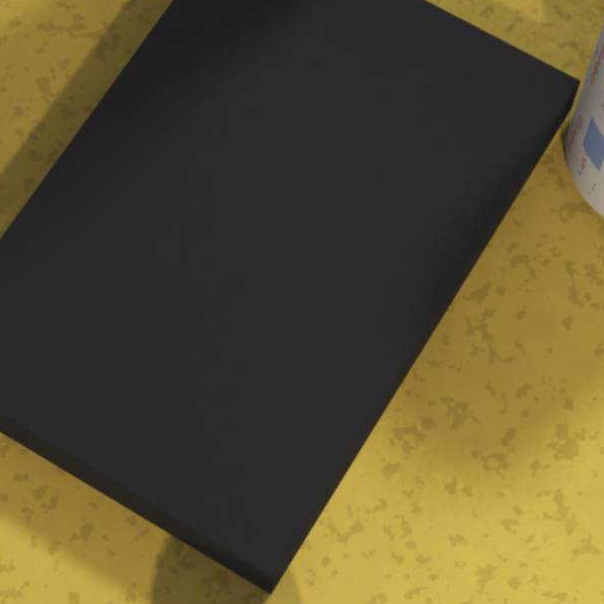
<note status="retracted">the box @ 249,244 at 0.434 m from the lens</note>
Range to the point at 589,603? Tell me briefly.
Its depth is about 0.814 m.
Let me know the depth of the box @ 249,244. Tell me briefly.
The depth is 0.839 m.
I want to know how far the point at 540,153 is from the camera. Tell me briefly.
Somewhere near 0.875 m.
